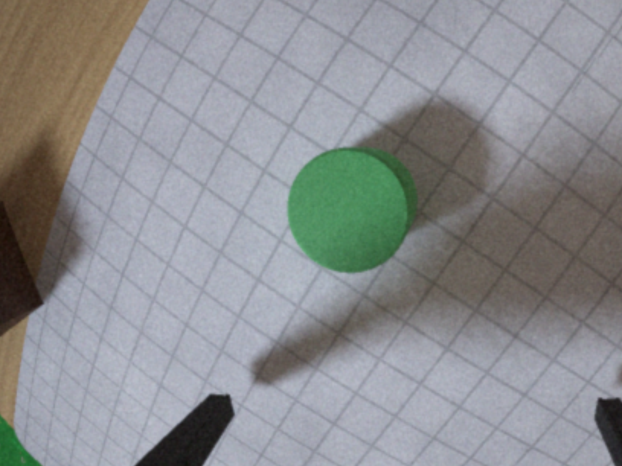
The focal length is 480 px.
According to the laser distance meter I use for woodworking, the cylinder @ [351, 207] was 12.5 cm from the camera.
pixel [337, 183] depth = 12.5 cm
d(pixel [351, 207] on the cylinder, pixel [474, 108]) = 5.2 cm
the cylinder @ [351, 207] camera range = 12.5 cm
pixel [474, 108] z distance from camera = 13.8 cm
